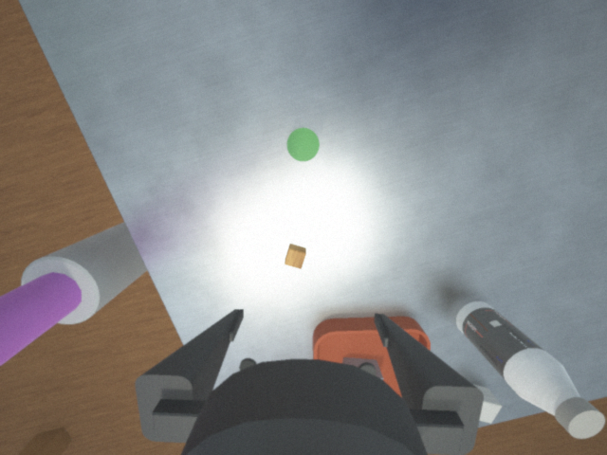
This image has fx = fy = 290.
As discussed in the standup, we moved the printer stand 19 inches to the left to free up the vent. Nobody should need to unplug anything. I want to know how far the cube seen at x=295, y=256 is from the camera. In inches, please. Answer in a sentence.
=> The camera is separated from the cube seen at x=295, y=256 by 13.1 inches.
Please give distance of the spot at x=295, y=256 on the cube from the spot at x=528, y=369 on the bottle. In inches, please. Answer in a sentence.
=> A string stretched from the spot at x=295, y=256 on the cube to the spot at x=528, y=369 on the bottle would measure 10 inches.
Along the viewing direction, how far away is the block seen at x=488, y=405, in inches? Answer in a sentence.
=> The camera is separated from the block seen at x=488, y=405 by 15.2 inches.
